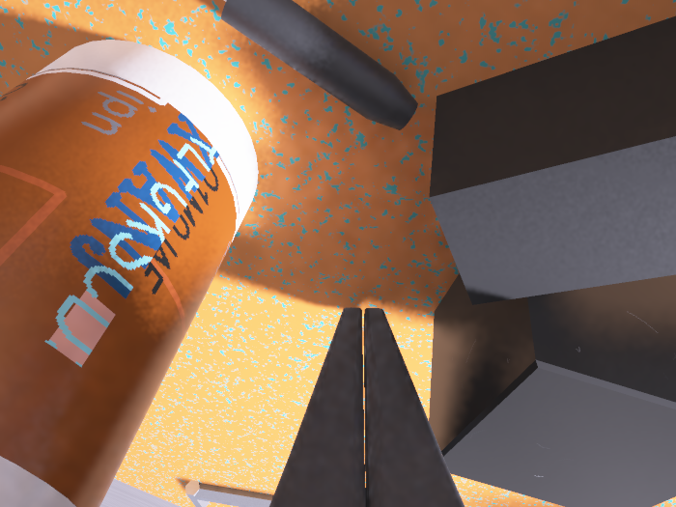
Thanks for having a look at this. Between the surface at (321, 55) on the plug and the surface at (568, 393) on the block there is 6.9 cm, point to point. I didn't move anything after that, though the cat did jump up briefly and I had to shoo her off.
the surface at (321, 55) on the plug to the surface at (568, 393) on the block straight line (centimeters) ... 6.9
